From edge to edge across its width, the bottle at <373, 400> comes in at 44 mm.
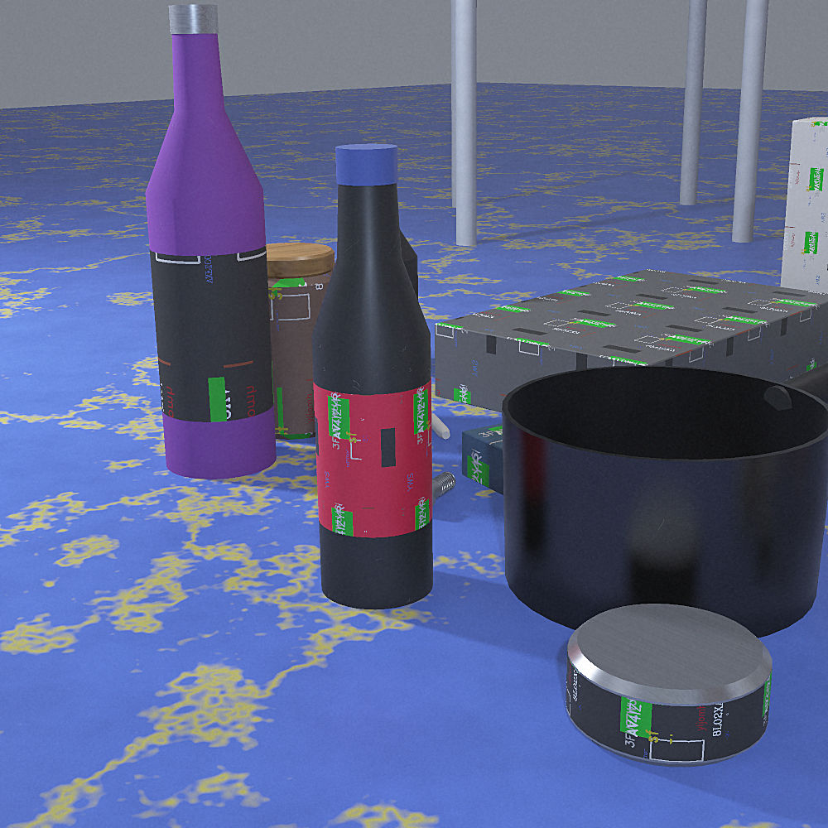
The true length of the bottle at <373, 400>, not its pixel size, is 175 mm.
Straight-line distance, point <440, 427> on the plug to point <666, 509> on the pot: 259 mm.
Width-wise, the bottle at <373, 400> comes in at 44 mm.
